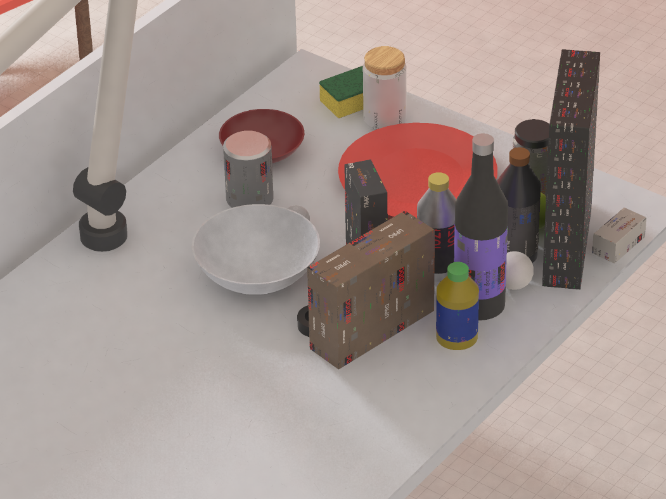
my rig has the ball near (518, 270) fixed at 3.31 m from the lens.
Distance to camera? 3.31 m.
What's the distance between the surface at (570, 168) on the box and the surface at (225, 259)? 0.49 m.
